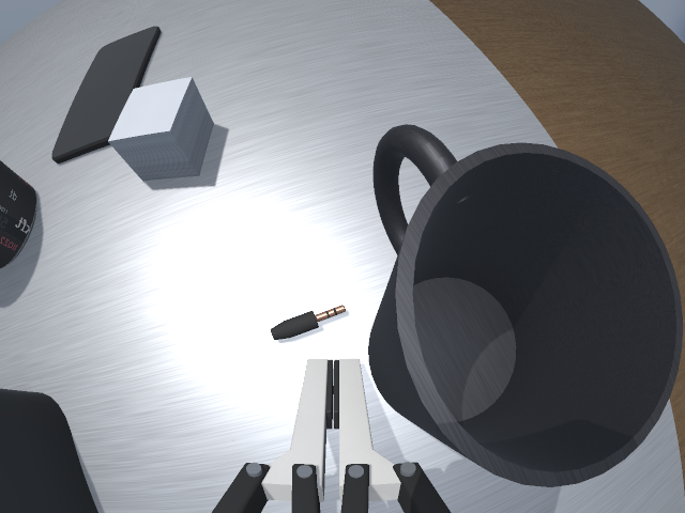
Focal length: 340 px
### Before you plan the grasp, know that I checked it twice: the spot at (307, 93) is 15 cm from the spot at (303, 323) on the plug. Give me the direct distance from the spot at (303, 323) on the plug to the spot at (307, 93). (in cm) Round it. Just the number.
15

